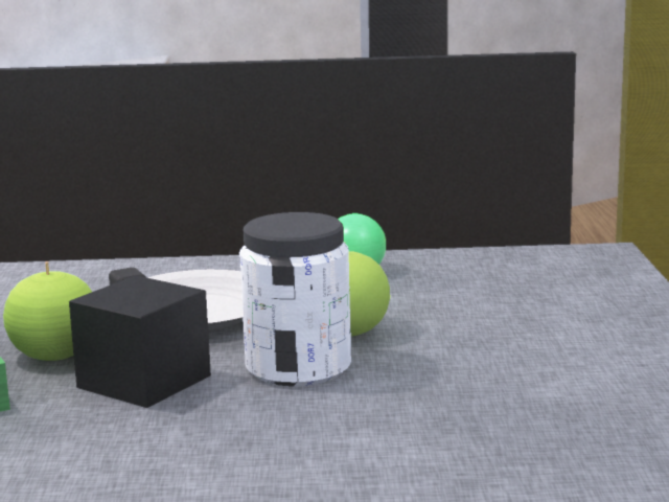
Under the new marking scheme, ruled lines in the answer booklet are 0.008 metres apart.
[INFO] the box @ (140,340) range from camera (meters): 0.89
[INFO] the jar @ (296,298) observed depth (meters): 0.91
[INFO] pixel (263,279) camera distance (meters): 0.91
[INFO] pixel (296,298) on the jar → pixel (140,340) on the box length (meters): 0.12
